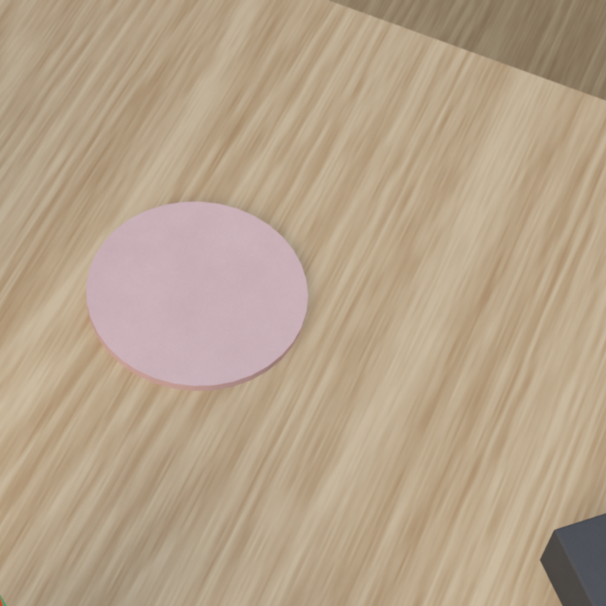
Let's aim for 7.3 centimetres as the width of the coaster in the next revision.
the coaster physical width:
9 centimetres
